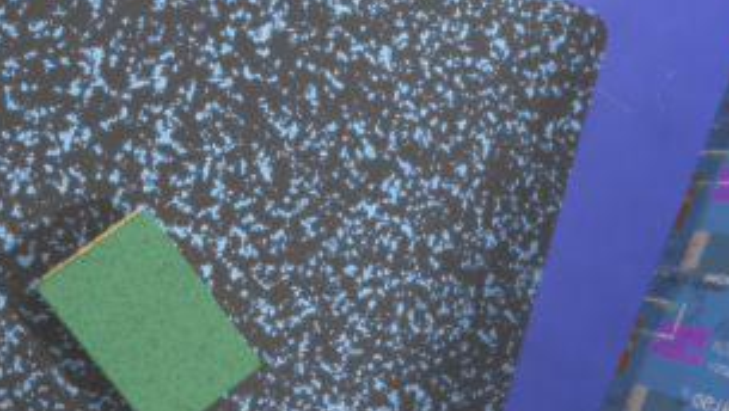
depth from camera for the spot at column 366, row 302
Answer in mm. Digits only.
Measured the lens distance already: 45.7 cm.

457

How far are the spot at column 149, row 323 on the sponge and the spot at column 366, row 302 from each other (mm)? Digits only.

141

